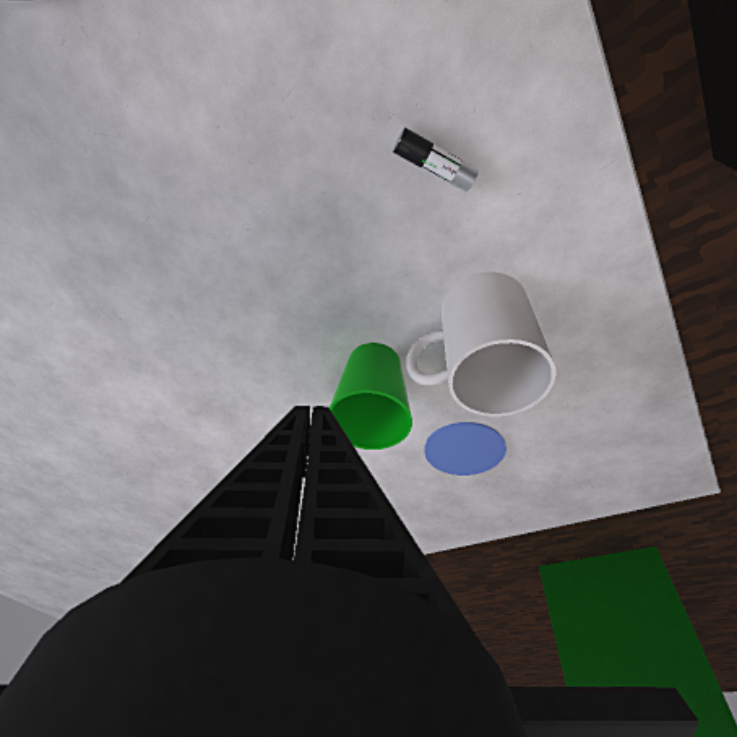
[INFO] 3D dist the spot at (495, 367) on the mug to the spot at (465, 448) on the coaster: 172mm
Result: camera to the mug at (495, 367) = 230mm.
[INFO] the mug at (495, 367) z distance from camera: 230mm
